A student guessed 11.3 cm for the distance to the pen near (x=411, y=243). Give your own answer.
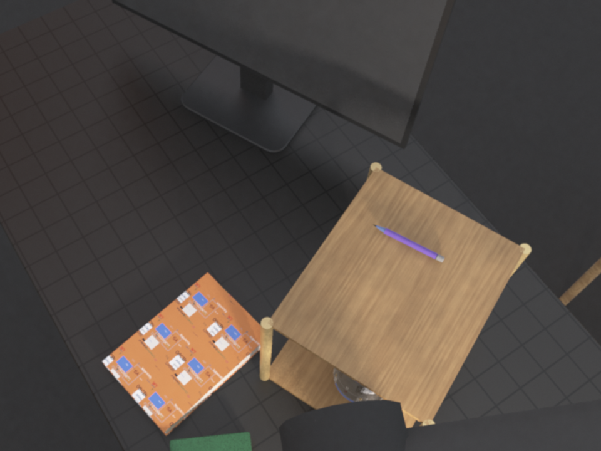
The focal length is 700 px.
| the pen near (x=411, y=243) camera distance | 90.8 cm |
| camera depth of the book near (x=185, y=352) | 104.2 cm |
